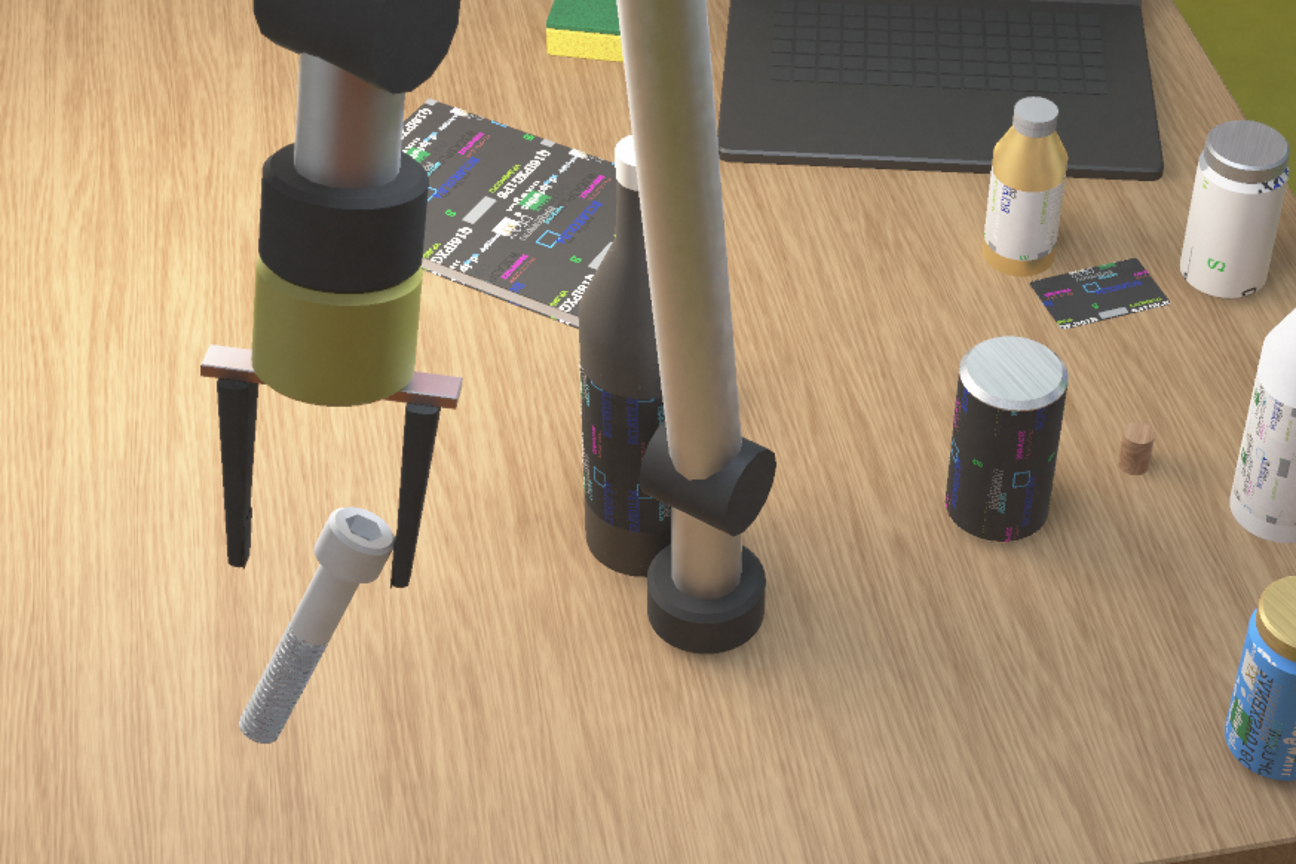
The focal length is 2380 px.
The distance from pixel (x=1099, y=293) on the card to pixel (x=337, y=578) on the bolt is 790mm.
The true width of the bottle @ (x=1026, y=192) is 50mm.
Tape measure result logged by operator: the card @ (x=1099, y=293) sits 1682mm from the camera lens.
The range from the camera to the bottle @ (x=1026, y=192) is 1646mm.
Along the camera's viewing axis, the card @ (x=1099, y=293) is 1682mm out.
